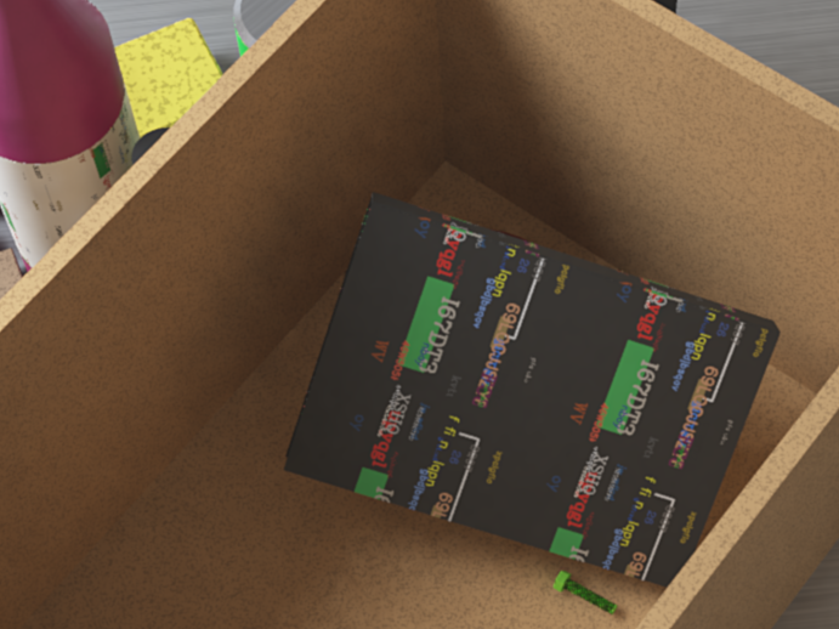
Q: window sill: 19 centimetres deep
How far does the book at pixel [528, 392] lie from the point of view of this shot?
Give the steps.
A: Real size ≈ 13.8 cm
Edge pixels: (488, 532), (576, 258)
Size in pixels = √((576 − 488)² + (532 − 258)²) = 288 px
Focal length ≈ 2130 px
Distance from the camera = focal length × real size ÷ size in pixels = 2130 × 13.8 ÷ 288 = 102.1 cm
